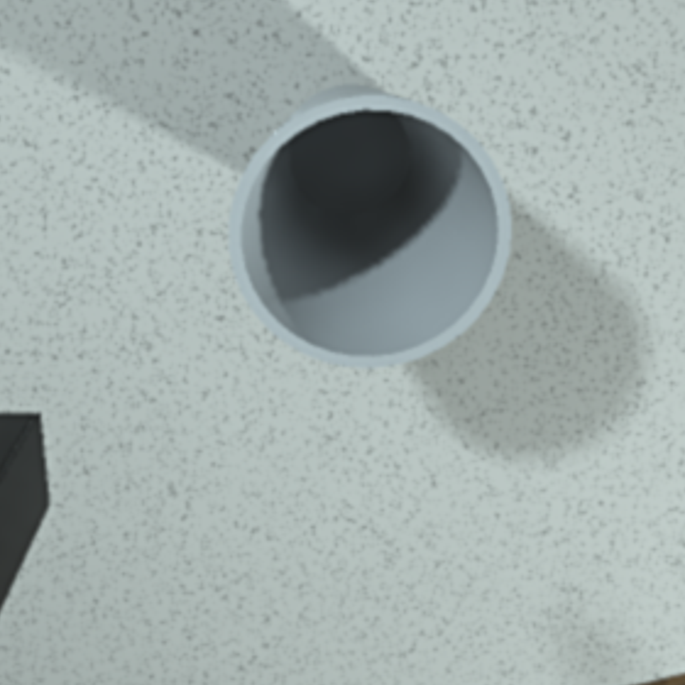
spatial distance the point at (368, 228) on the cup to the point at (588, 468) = 13.1 centimetres
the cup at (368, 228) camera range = 30.2 centimetres
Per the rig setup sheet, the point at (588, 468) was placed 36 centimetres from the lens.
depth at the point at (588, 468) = 36 centimetres
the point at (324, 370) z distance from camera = 34.1 centimetres
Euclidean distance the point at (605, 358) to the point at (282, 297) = 15.3 centimetres
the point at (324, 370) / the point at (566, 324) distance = 8.7 centimetres
